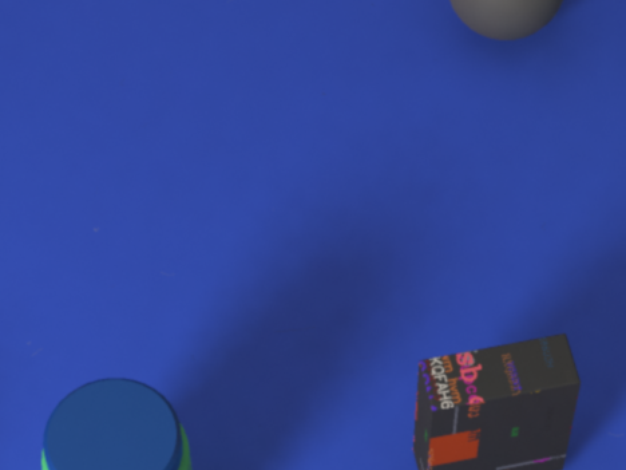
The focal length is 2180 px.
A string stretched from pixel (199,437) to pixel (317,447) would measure 5.9 cm.
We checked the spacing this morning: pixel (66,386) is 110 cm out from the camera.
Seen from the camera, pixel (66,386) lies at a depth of 110 cm.
